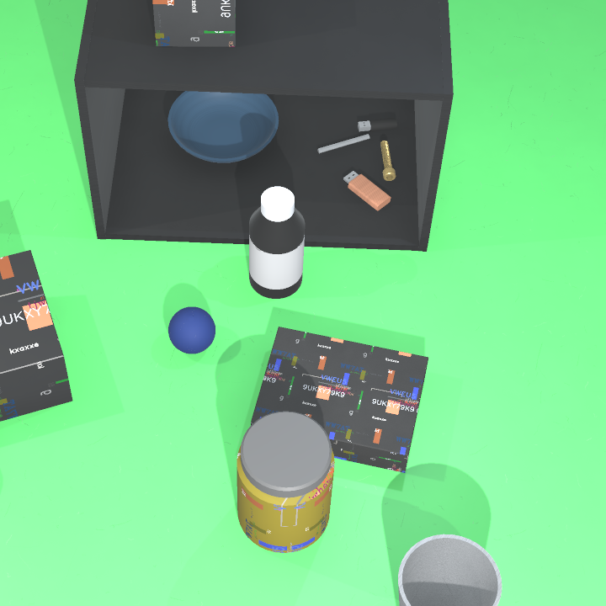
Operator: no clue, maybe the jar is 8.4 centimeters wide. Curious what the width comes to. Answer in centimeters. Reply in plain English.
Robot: The span of the jar from edge to edge is 7.4 cm.
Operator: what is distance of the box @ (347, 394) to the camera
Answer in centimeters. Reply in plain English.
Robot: Relative to the camera, the box @ (347, 394) sits at a depth of 118.9 cm.
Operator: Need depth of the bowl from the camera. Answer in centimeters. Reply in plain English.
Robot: Measured from the camera, the bowl is 139.7 cm away.
